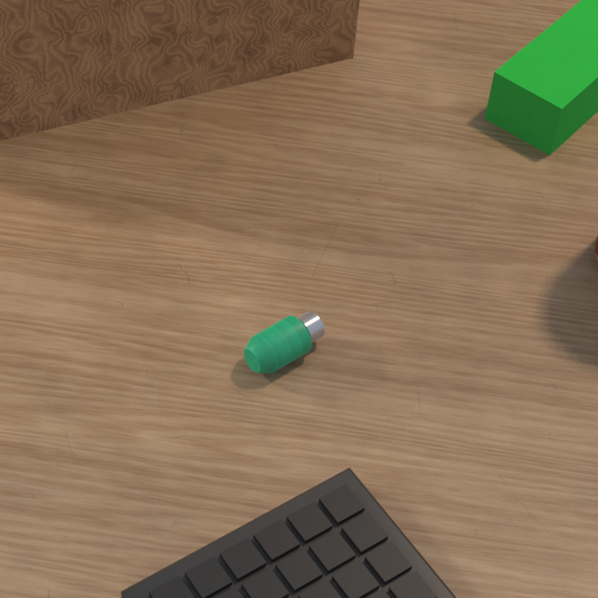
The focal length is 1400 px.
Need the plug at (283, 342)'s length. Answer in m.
0.047 meters
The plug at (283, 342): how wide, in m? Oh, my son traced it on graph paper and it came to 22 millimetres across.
0.022 meters
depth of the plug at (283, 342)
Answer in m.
0.752 meters
